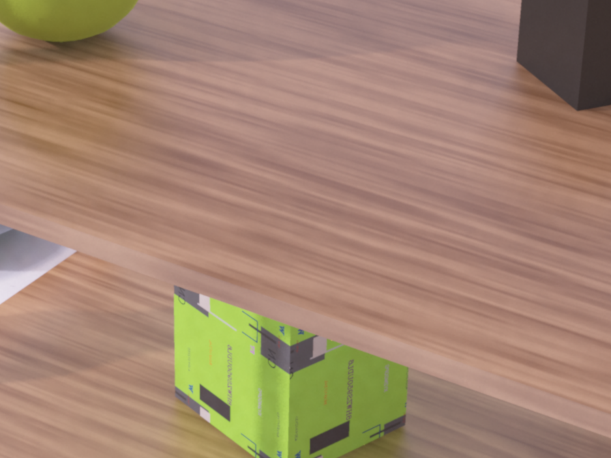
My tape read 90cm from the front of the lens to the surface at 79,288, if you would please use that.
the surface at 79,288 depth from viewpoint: 90cm.
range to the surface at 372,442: 80.2cm.
